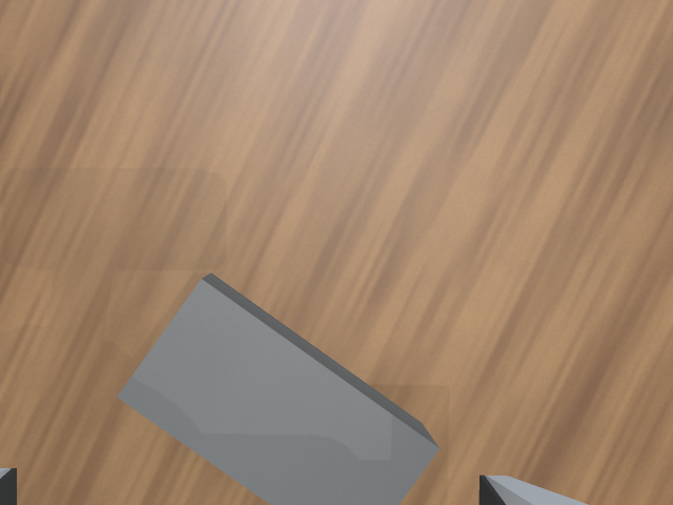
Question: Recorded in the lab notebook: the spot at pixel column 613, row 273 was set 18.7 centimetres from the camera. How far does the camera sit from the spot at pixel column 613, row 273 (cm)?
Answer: 18.7 centimetres, as you mentioned.

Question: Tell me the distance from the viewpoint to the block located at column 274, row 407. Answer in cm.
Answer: Depth: 15.9 centimetres.

